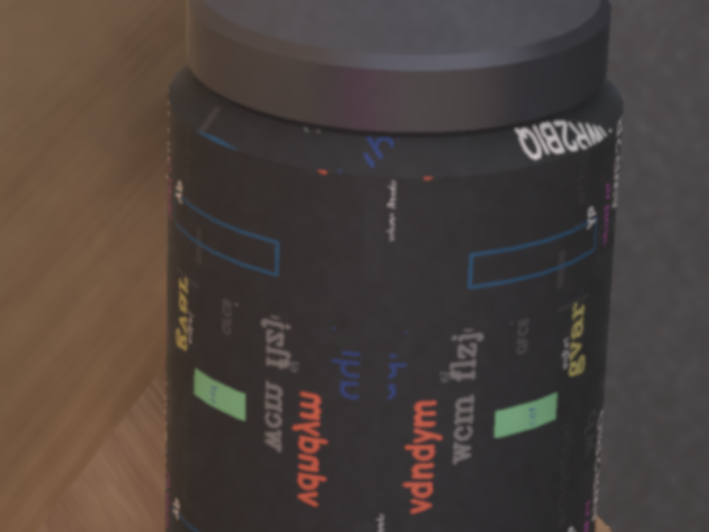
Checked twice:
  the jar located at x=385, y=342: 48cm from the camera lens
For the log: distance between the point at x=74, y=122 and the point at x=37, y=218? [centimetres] 2.2cm
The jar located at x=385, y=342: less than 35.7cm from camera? Nope
